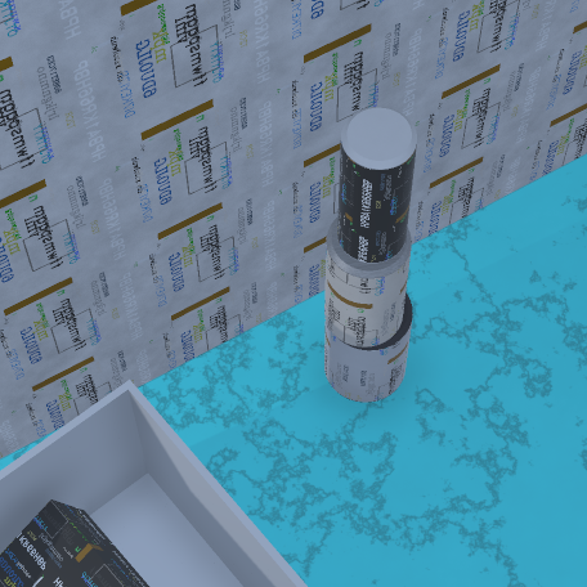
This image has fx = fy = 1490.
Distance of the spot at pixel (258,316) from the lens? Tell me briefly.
Somewhere near 189.3 cm.
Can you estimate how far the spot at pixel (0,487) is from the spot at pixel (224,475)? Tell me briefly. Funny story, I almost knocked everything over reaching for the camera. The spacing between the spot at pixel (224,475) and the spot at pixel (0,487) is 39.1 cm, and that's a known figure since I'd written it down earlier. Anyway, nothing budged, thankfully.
Straight line: 39.1 cm.
